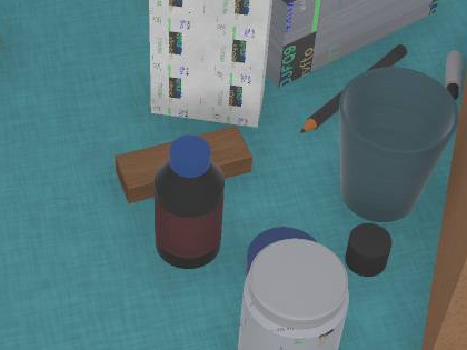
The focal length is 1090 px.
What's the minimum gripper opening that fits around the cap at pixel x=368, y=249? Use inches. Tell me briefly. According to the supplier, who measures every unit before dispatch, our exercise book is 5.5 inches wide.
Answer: 1.3 inches, roughly.
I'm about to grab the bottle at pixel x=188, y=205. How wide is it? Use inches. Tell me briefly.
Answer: Approximately 2 inches.
